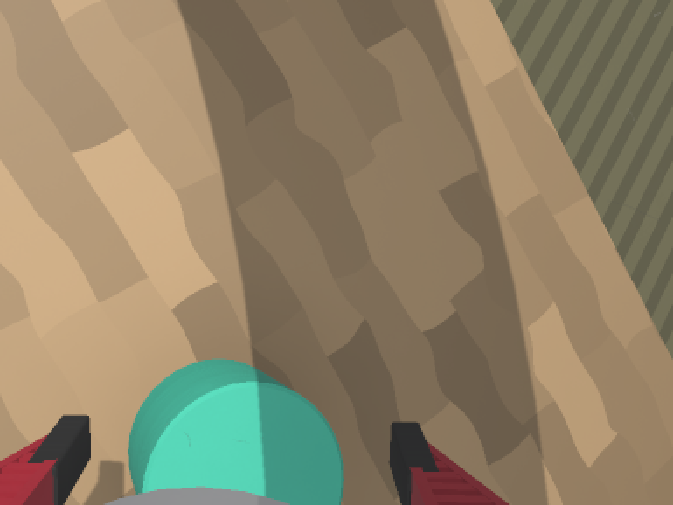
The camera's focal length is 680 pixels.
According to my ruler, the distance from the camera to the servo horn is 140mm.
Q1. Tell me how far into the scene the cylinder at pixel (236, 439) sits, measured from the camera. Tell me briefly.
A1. Roughly 173mm from the viewpoint.

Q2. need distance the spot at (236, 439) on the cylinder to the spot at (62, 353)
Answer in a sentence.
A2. They're about 62mm apart.

